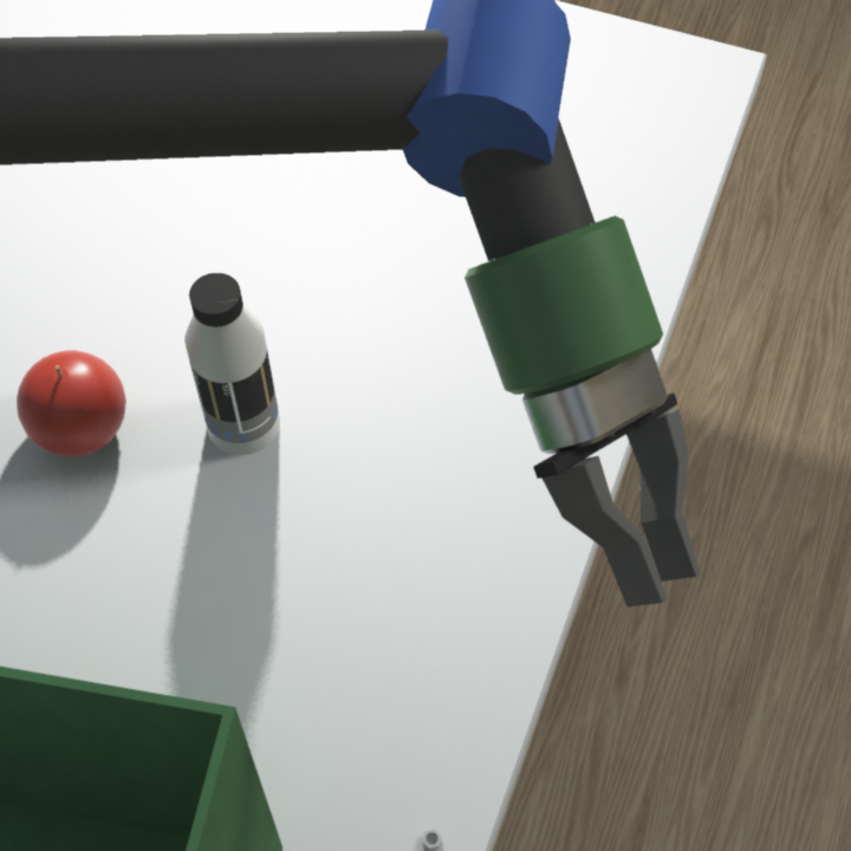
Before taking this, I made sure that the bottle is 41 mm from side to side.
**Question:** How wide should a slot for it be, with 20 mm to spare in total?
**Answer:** 61 mm

